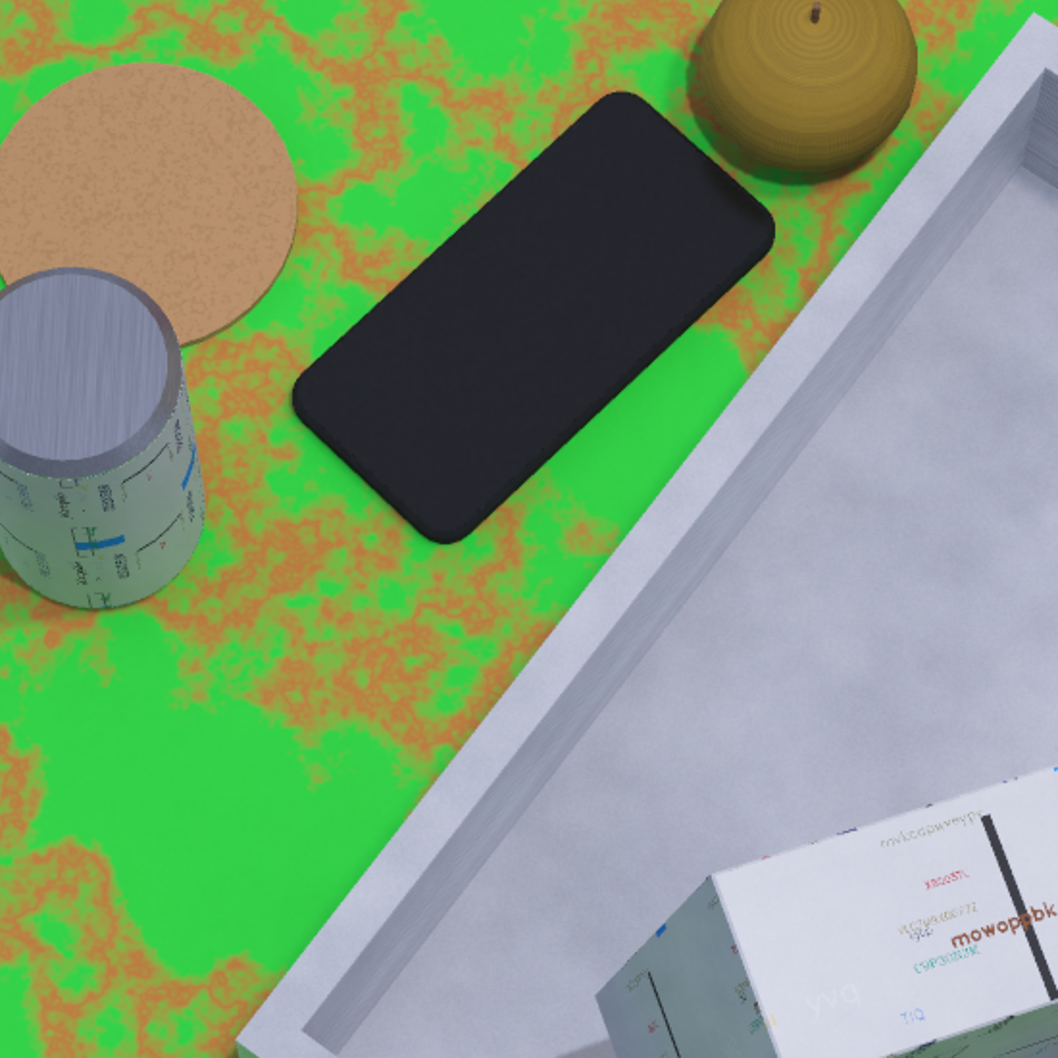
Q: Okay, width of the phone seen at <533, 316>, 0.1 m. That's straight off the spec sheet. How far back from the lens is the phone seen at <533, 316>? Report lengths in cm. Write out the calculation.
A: Physical size ≈ 10.0 cm (from the question)
Edge pixels: (456, 232), (612, 398)
Size in pixels = √((612 − 456)² + (398 − 232)²) = 228 px
Focal length ≈ 4790 px
Distance = focal length × physical size ÷ size in pixels = 4790 × 10.0 ÷ 228 = 210.1 cm
